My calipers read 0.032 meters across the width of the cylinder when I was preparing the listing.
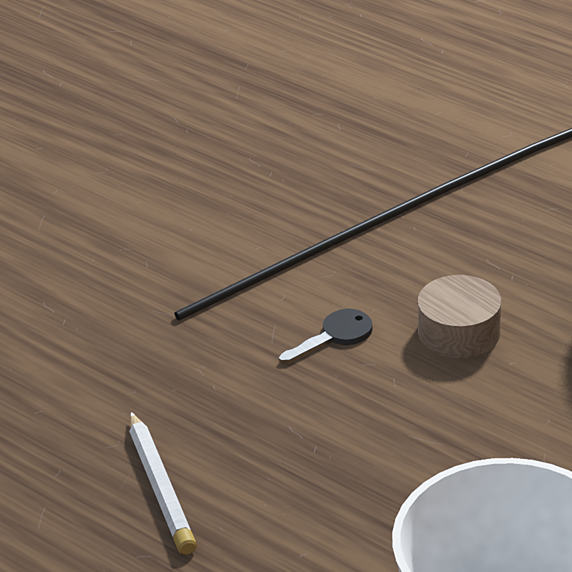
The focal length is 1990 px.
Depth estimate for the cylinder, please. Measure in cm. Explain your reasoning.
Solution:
Real size = 3.2 cm, as given
Opposite edges: (418, 316), (500, 316)
Size in the image = 500 - 418 = 82 px
Distance = focal length * real size / size in the image = 1990 * 3.2 / 82 = 77.7 cm
